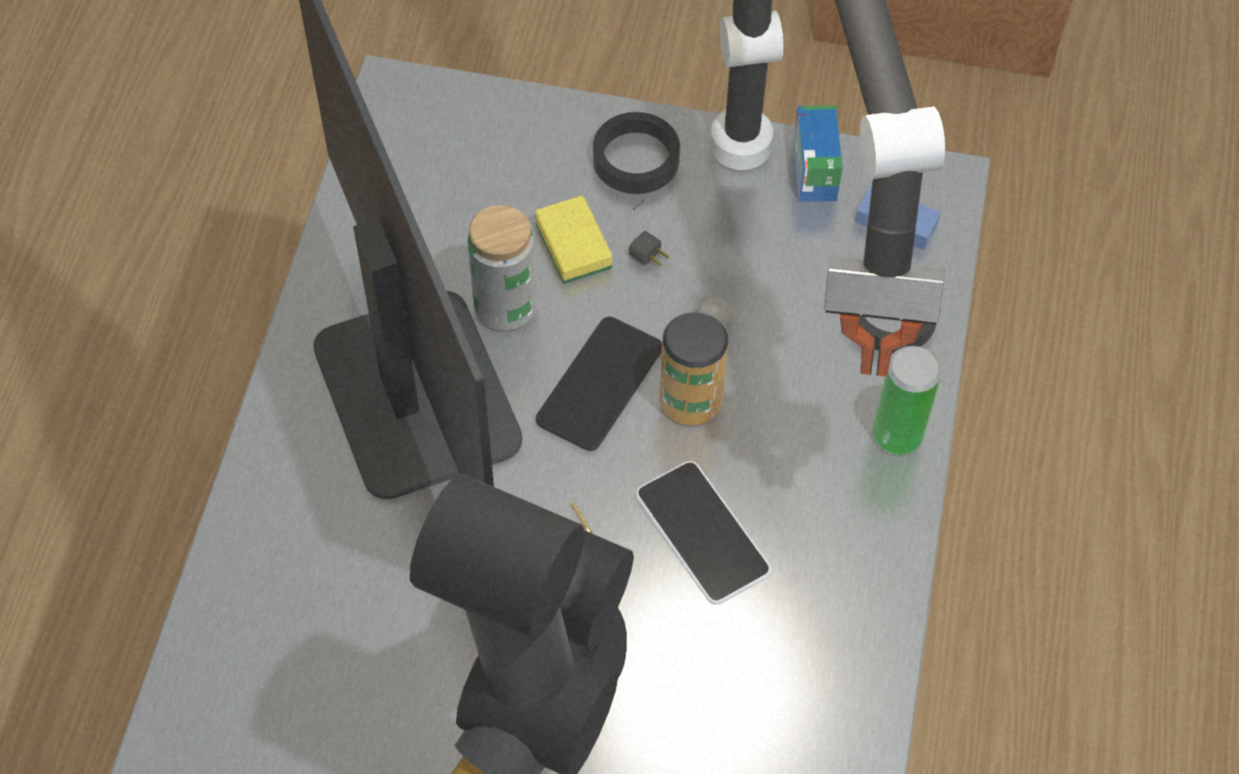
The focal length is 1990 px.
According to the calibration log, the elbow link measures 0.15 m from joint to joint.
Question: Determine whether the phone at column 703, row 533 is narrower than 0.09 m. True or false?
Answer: true

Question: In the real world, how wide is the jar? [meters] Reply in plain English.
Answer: Maybe 0.06 m.

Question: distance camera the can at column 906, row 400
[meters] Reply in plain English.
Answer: Estimated at 1.96 m.

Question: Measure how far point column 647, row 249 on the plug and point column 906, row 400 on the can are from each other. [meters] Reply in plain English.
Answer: That's roughly 0.36 m.

